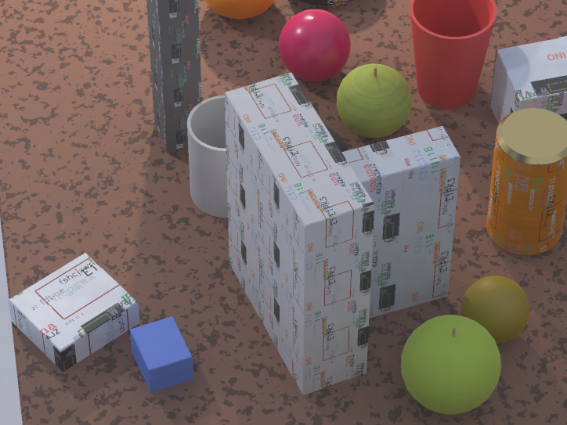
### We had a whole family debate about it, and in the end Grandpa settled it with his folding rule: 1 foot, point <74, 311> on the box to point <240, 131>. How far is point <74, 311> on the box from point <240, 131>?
1 foot, as you mentioned.

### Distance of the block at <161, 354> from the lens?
7.9 feet.

